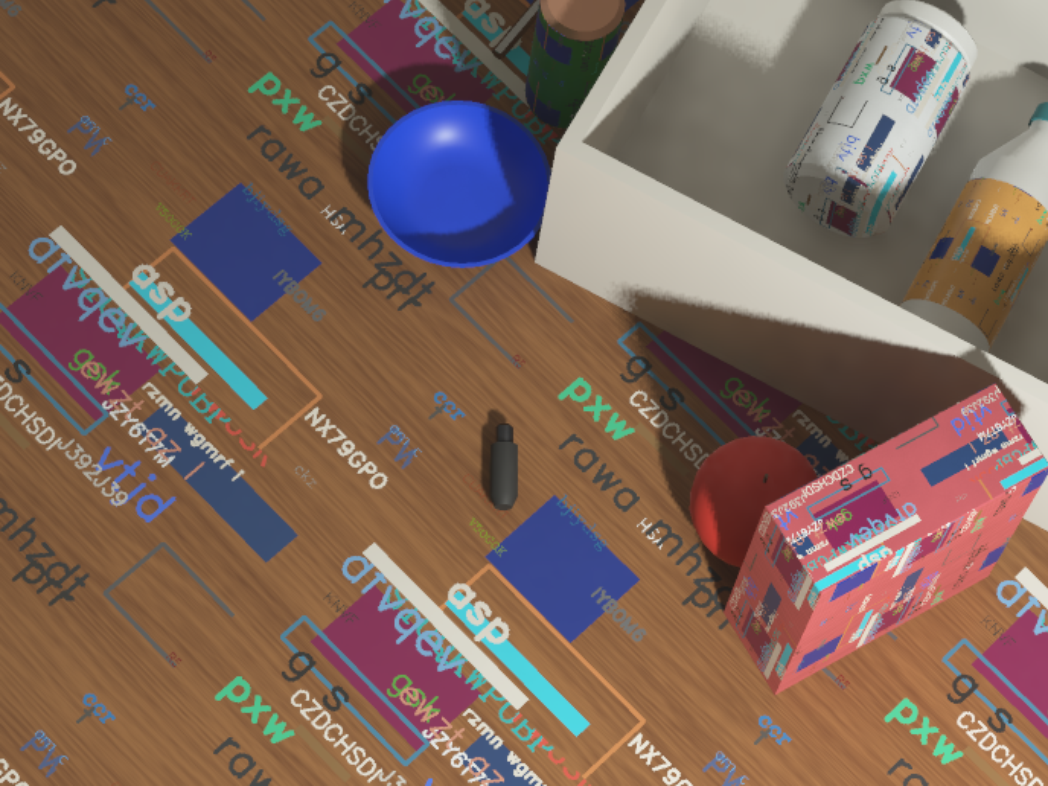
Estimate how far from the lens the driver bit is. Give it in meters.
The camera is 2.38 m from the driver bit.

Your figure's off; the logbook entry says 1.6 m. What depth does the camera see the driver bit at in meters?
1.6 m, as you mentioned.

